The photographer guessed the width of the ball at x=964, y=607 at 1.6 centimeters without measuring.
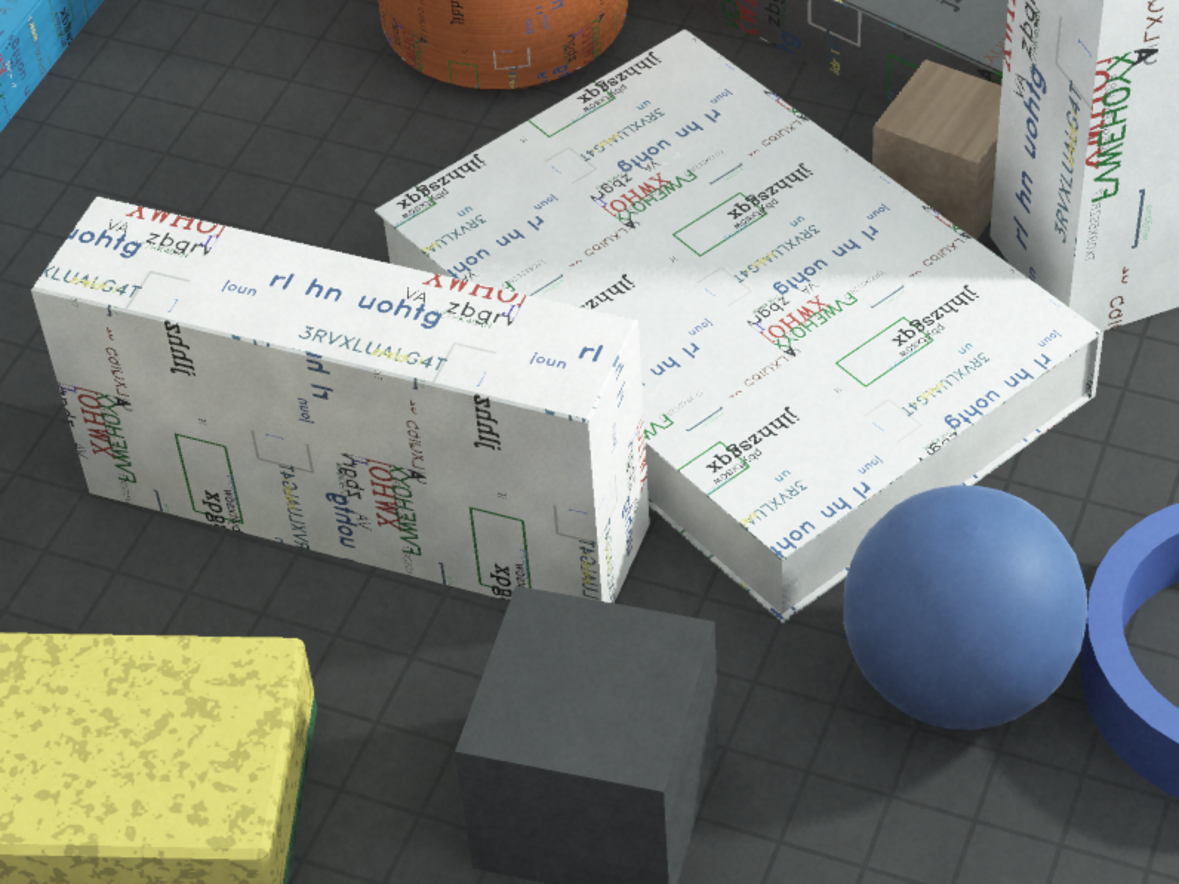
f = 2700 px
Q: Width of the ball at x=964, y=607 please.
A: 6.5 centimeters
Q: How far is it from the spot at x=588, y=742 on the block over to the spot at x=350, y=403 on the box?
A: 12.3 centimeters
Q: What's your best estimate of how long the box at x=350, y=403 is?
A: 17.5 centimeters
